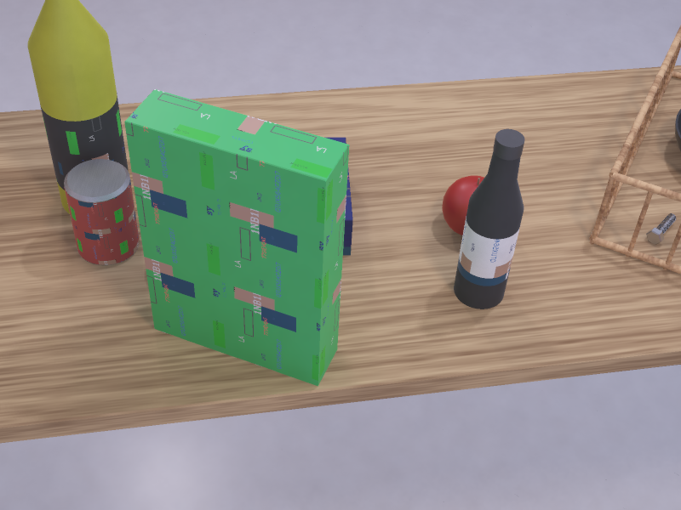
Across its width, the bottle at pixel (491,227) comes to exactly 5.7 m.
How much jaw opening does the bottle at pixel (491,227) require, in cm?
Roughly 5.7 cm. The 5.7 m figure must have the wrong number or unit.
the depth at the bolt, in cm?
123.8 cm.
